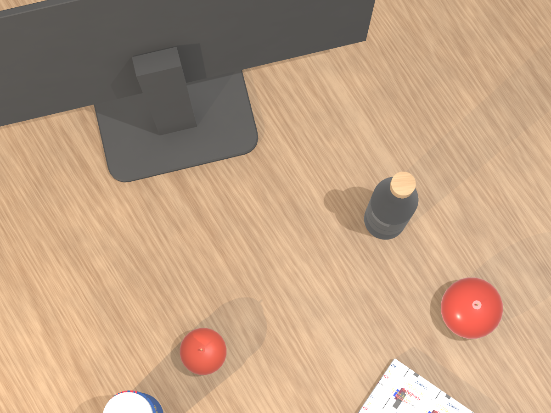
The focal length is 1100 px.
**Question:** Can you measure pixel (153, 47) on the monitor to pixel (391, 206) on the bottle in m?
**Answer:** About 0.36 meters.

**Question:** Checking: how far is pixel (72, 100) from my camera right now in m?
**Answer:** About 1.42 meters.

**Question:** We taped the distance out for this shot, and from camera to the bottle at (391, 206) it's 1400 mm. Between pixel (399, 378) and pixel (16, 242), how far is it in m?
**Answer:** About 0.57 meters.

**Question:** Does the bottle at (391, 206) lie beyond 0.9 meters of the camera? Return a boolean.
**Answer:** True

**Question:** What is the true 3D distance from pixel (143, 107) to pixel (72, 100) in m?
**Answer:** About 0.18 meters.

